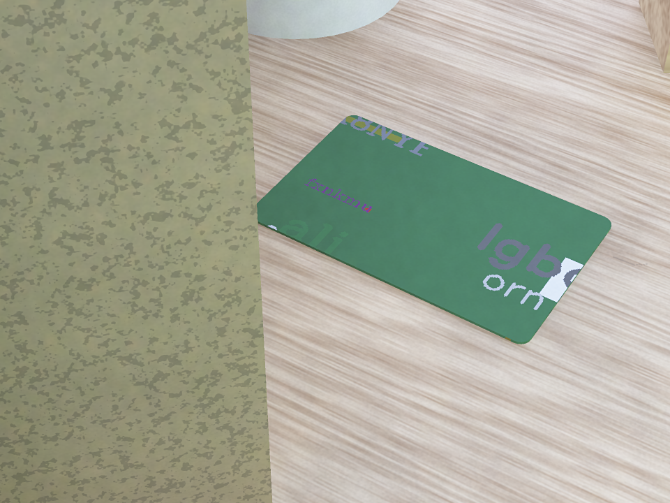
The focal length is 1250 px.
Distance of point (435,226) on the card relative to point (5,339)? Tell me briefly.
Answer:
Straight line: 14.9 centimeters.
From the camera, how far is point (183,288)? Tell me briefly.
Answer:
The depth is 22.3 centimeters.
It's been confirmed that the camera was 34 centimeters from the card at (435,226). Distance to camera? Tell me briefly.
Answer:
It's 34 centimeters.
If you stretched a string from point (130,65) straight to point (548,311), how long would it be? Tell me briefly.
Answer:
I get 16.2 centimeters.
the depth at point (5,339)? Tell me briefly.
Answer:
It's 22.1 centimeters away.
